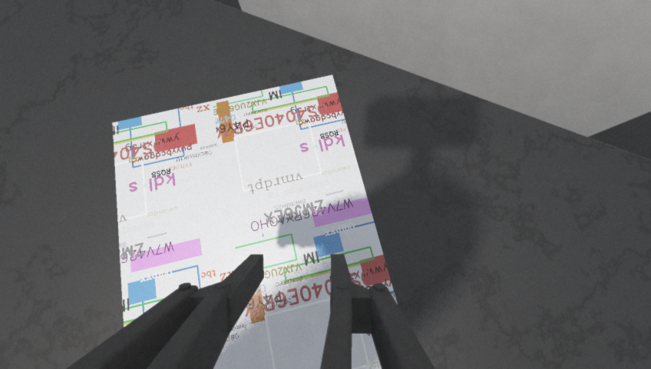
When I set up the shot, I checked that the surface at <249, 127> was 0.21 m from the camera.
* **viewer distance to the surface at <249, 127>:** 0.21 m
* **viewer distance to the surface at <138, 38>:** 0.23 m
